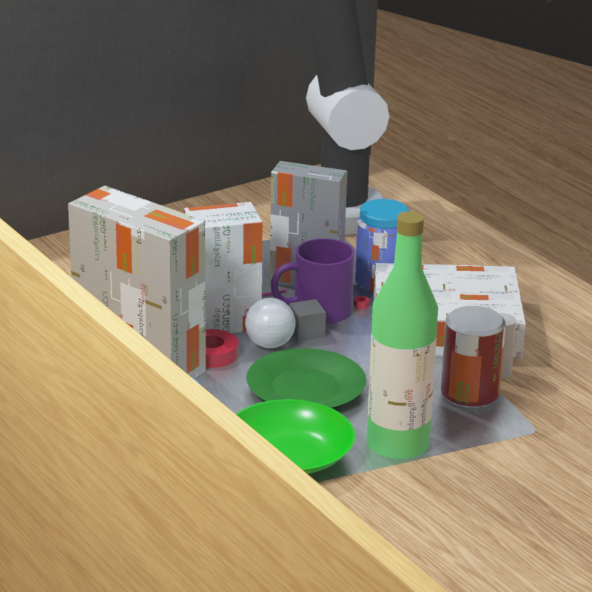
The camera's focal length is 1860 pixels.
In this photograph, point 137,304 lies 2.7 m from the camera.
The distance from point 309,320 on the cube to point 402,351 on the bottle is 0.38 m.
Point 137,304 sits 2.7 m from the camera.
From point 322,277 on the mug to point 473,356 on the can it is 0.33 m.
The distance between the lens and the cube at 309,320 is 2.86 m.
